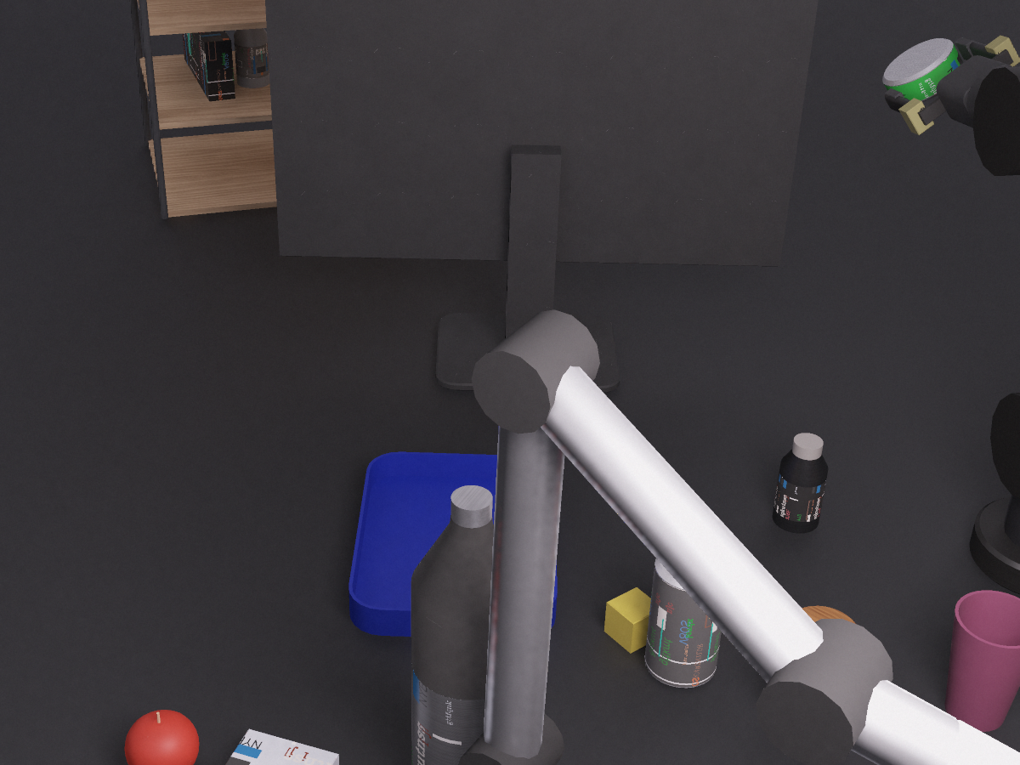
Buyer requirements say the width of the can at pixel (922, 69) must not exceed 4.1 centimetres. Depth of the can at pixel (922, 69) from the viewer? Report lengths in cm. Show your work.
Real span ≈ 7.7 cm
Edges: (901, 92), (951, 41)
Apparent span = √((951 - 901)² + (92 - 41)²) = 71 px
Focal length ≈ 1500 px
Distance from the camera = focal length × real span / apparent span = 1500 × 7.7 / 71 = 162.7 cm
